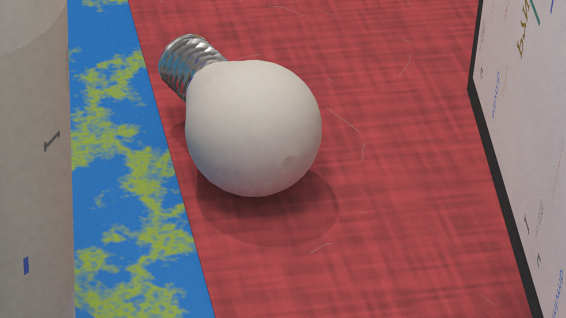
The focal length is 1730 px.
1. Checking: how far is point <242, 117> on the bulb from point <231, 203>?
About 1.8 in.
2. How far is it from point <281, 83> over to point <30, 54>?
About 7.3 in.
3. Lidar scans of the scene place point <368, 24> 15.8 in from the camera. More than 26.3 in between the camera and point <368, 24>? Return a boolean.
False
